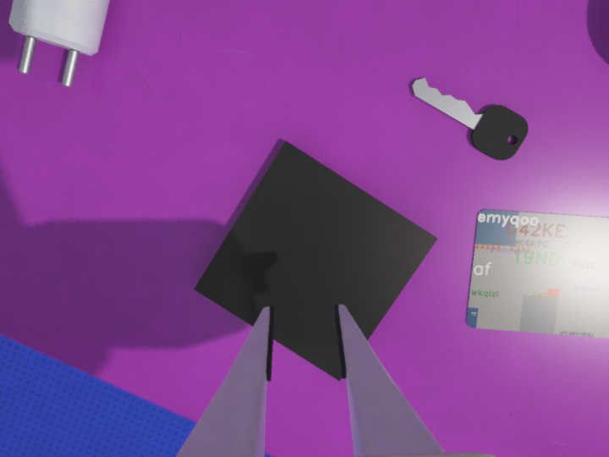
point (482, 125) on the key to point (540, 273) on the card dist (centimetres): 7
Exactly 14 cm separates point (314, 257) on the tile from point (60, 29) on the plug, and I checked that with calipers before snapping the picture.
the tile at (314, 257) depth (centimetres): 23
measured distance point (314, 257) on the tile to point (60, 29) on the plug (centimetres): 14
